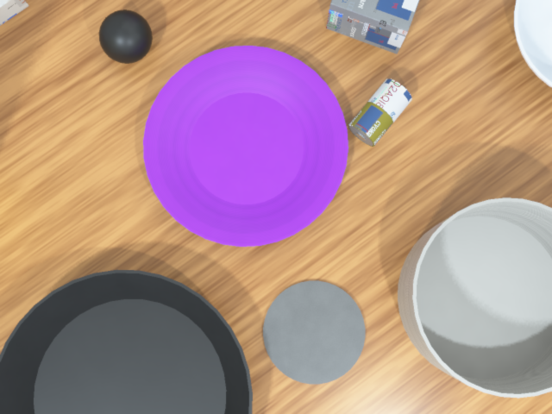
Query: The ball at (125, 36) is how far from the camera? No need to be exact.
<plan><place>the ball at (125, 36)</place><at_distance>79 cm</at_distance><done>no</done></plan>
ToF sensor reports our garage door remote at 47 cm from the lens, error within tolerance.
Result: ~70 cm
